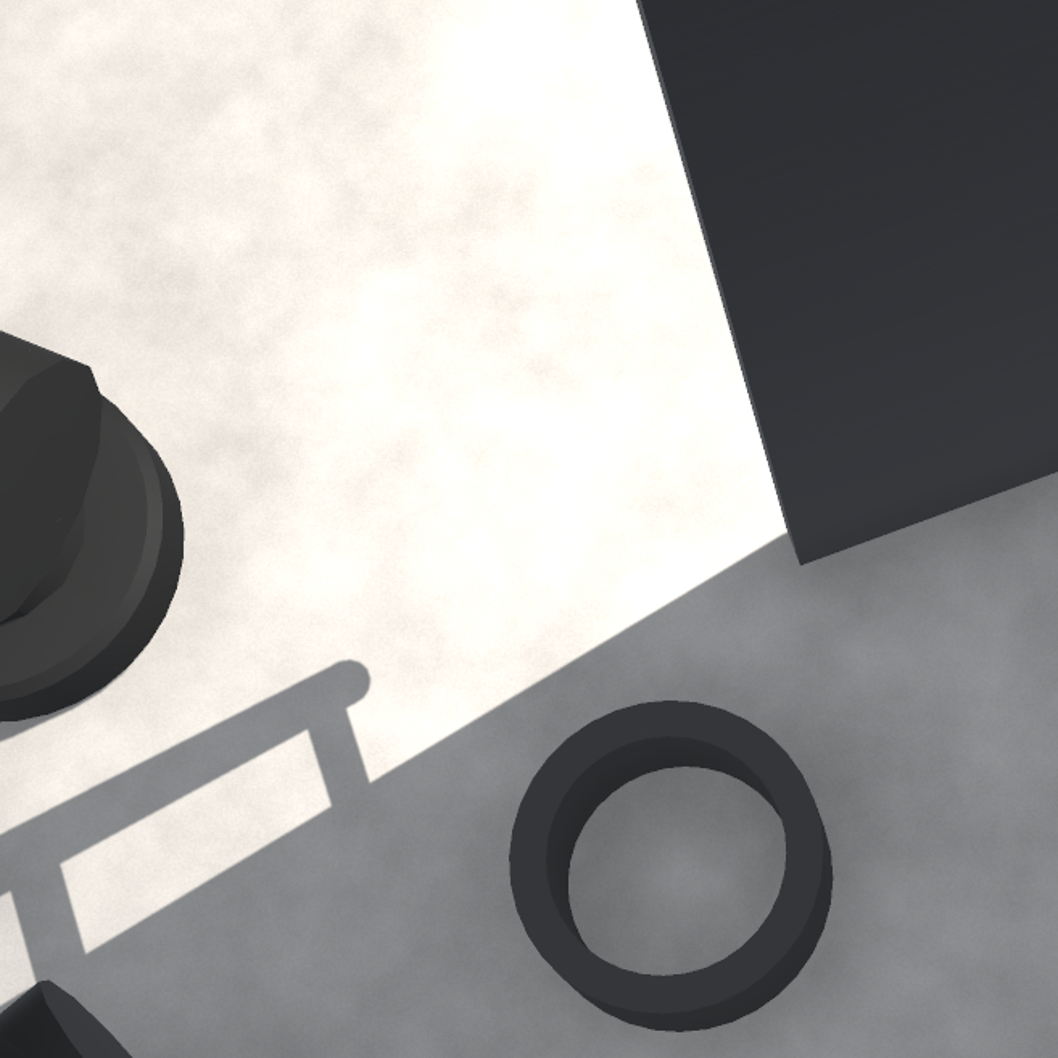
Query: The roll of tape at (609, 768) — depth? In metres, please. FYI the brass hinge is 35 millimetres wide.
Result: 1.006
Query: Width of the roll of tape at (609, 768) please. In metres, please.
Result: 0.105
